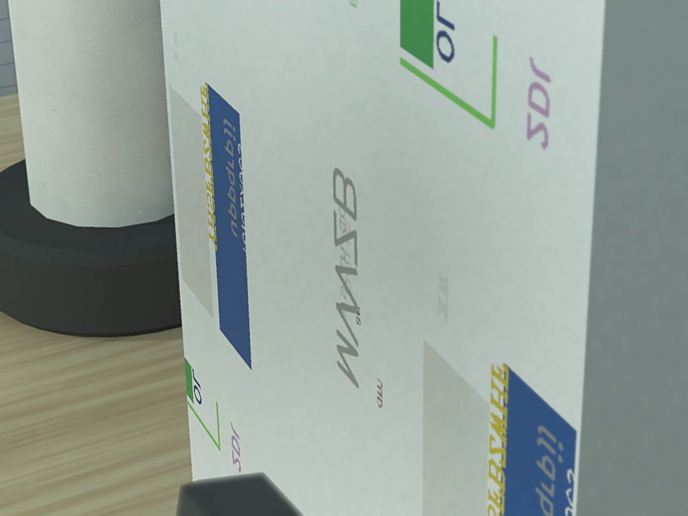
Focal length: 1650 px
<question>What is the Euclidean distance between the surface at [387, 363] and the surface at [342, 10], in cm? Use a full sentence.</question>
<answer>In the real scene, the surface at [387, 363] and the surface at [342, 10] are separated by 6.3 centimeters, point to point.</answer>
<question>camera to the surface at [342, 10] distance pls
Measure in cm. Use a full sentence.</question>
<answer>The camera is separated from the surface at [342, 10] by 28.4 centimeters.</answer>
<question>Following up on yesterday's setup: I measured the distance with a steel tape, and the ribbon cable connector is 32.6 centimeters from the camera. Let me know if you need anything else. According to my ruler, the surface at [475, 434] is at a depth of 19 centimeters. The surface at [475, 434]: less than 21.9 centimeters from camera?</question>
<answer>Yes</answer>
